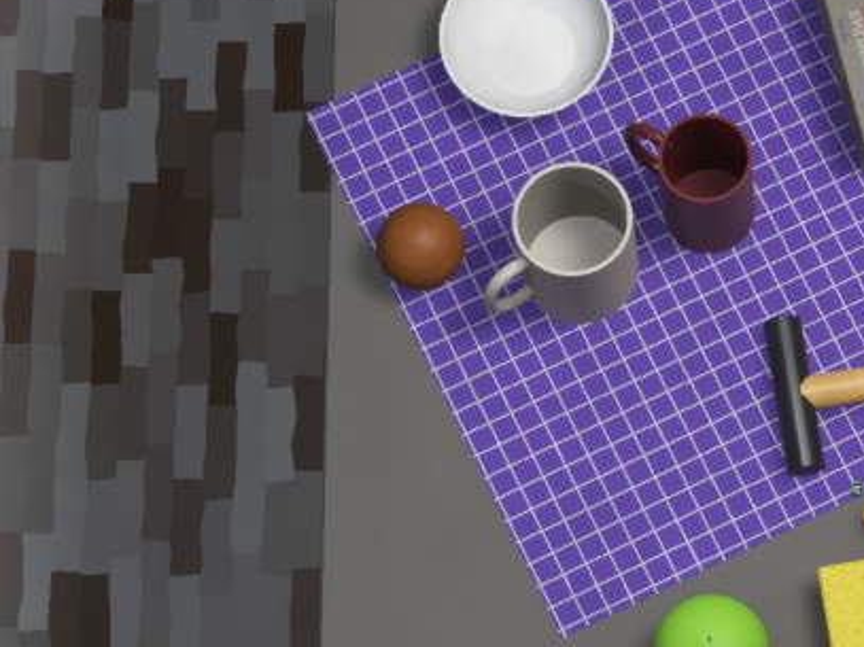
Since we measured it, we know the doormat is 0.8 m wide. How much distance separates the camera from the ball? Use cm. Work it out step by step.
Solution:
Physical size ≈ 6.0 cm
Opposite edges: (376, 246), (463, 246)
Apparent size = 463 - 376 = 87 px
Focal length ≈ 4910 px
Depth = focal length · physical size / apparent size = 4910 · 6.0 / 87 = 338.6 cm
